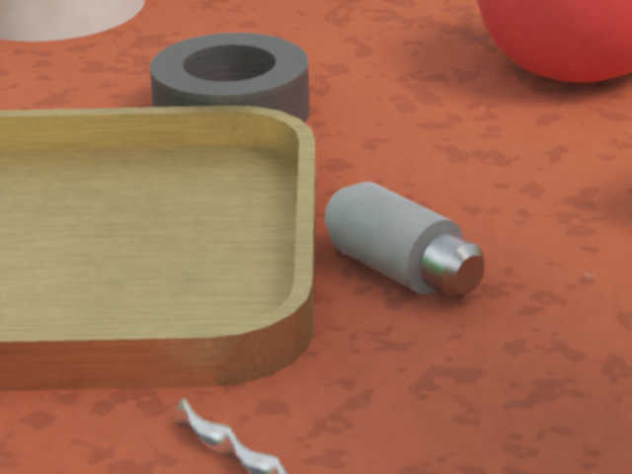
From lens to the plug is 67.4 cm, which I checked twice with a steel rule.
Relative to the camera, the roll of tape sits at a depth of 83.1 cm.
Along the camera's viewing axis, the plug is 67.4 cm out.
